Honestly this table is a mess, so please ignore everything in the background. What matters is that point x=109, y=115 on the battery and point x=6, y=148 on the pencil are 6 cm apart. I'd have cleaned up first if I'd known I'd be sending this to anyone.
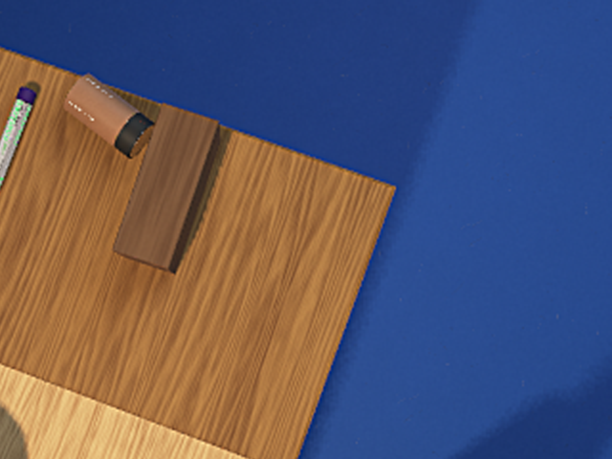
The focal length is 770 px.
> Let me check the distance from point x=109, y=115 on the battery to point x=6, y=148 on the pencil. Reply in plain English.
Straight line: 6 cm.
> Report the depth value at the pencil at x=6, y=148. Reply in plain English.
That's 39.4 cm.
